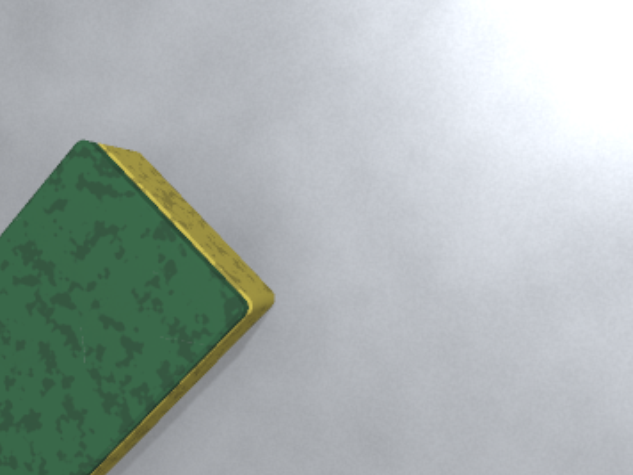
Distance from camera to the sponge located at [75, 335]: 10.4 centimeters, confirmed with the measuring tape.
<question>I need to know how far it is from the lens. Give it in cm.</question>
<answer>10.4</answer>
